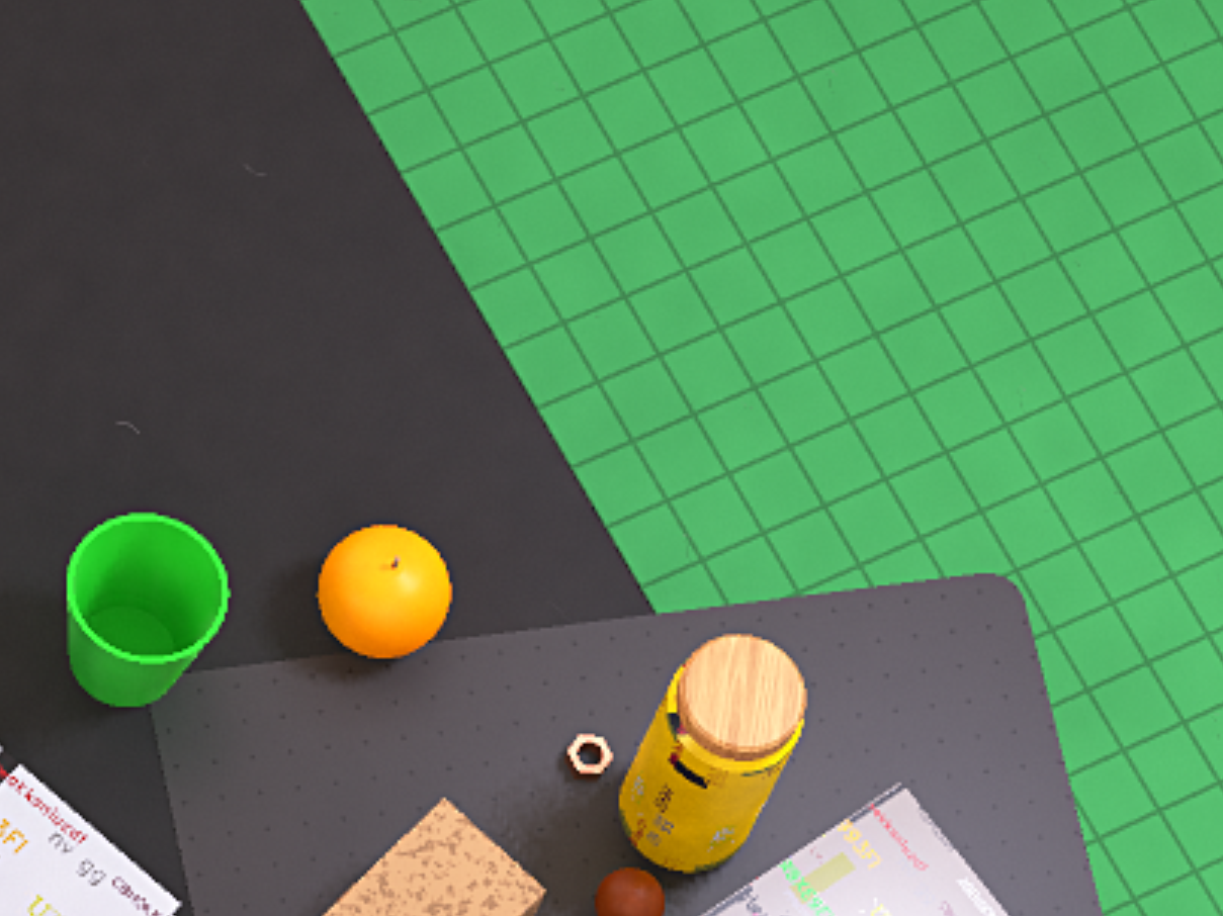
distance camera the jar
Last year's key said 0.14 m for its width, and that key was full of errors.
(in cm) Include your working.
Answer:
Real size ≈ 6.3 cm
Endpoints: (654, 723), (773, 783)
Size in the image = √((773 − 654)² + (783 − 723)²) = 133 px
Focal length ≈ 9240 px
Distance from the camera = focal length × real size / size in the image = 9240 × 6.3 / 133 = 437.7 cm
